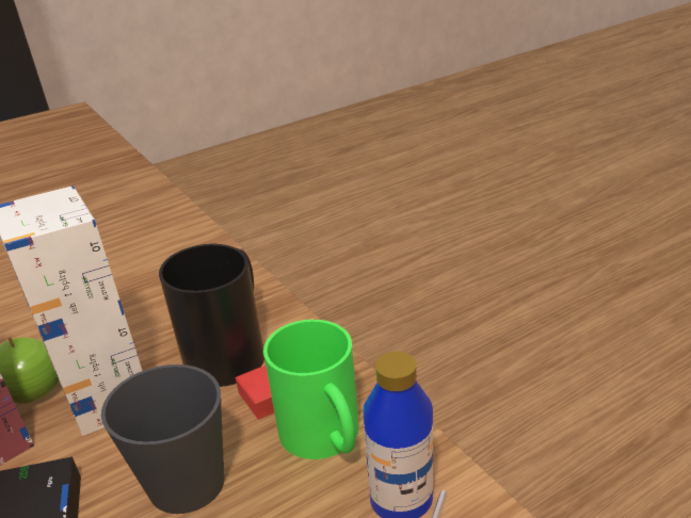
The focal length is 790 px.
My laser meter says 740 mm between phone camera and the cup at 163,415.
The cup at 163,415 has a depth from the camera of 740 mm.
